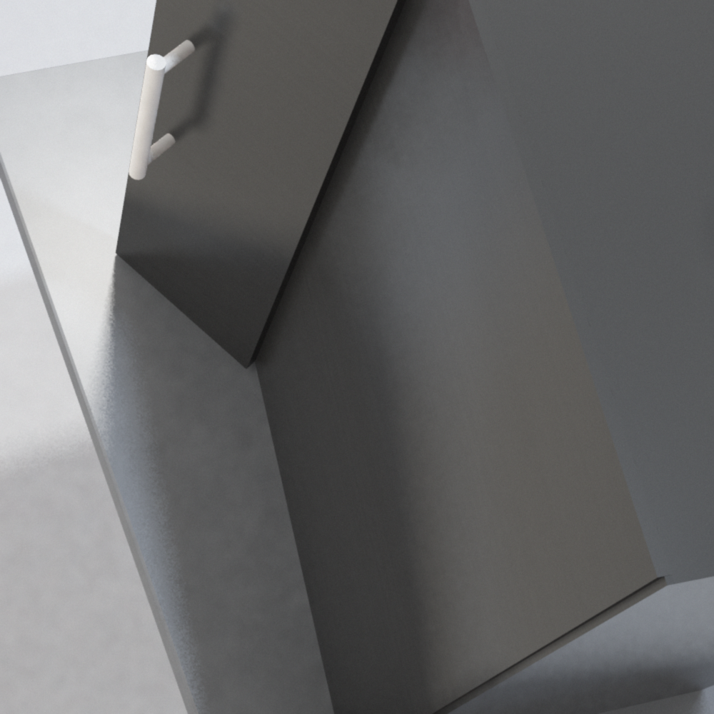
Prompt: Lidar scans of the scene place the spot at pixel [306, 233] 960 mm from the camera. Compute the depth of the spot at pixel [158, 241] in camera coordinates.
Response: 1105 mm

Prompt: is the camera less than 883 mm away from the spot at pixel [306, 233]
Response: No

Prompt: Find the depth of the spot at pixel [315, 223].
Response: 946 mm

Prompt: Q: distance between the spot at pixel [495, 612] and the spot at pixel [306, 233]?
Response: 354 mm

